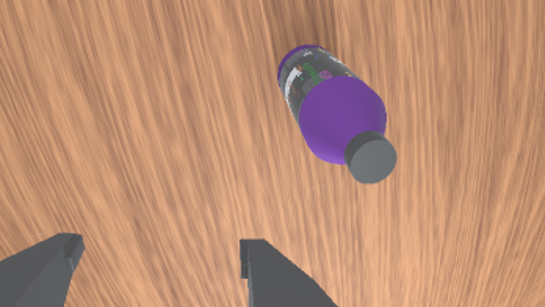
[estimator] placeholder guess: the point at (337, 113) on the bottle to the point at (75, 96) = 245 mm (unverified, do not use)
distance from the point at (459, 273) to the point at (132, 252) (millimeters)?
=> 498
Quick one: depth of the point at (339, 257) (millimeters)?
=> 513
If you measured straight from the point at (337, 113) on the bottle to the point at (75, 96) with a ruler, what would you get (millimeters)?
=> 269
